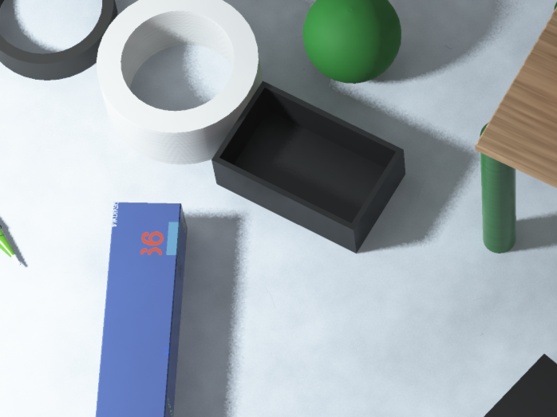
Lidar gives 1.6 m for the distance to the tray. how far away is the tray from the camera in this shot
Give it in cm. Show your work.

Depth ≈ 160.0 cm (your figure)
No estimate is needed, so the answer is 160.0 cm.
